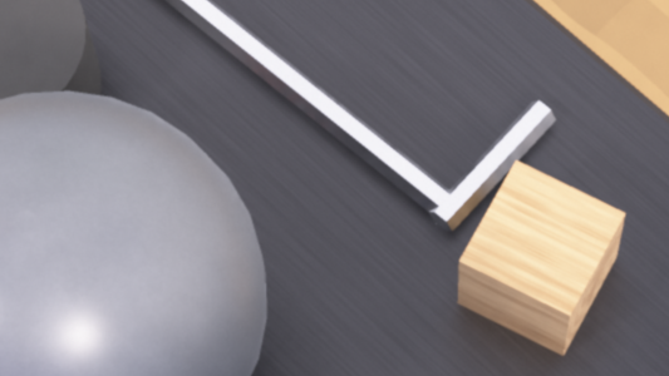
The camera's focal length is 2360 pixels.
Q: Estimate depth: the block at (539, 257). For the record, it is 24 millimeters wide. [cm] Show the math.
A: Physical size = 2.4 cm (given)
Edges: (479, 227), (599, 287)
Size in pixels = √((599 - 479)² + (287 - 227)²) = 134 px
Distance = focal length · physical size / size in pixels = 2360 · 2.4 / 134 = 42.3 cm
